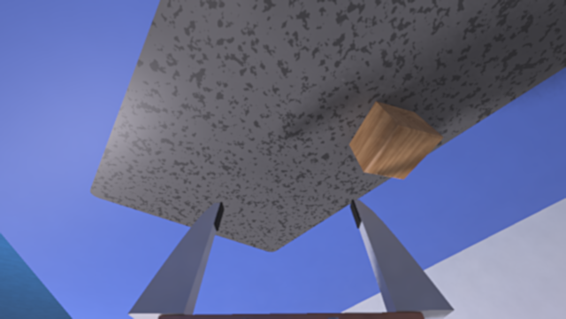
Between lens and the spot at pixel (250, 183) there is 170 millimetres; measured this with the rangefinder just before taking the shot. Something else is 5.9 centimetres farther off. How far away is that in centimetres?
22.9 centimetres
